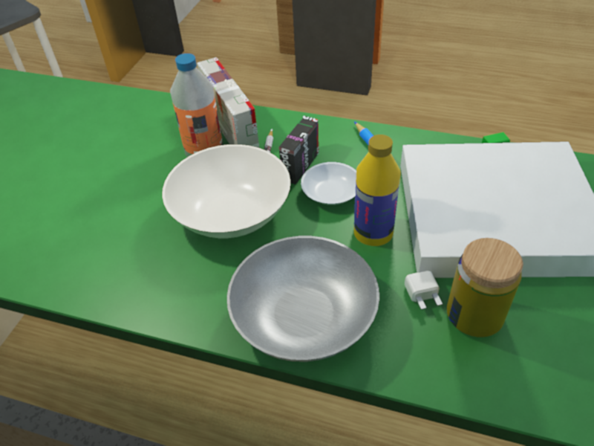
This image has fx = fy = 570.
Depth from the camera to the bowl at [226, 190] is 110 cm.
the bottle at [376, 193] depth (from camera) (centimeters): 90
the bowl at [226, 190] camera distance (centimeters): 110
